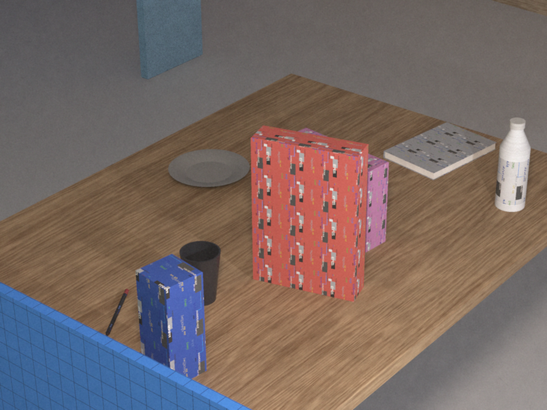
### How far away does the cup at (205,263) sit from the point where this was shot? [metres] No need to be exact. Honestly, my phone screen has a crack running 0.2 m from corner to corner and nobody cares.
2.2 m.

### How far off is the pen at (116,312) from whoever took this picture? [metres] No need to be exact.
2.2 m.

